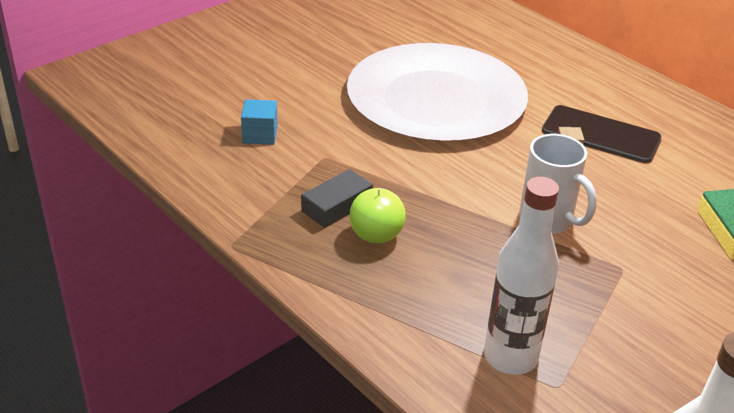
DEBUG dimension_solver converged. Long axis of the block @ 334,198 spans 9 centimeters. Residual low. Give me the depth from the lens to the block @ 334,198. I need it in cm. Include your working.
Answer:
Real size ≈ 9.0 cm, as given
Edges: (306, 214), (366, 180)
Size in the image = √((366 - 306)² + (214 - 180)²) = 69 px
Focal length ≈ 970 px
Depth = focal length × real size / size in the image = 970 × 9.0 / 69 = 126.5 cm
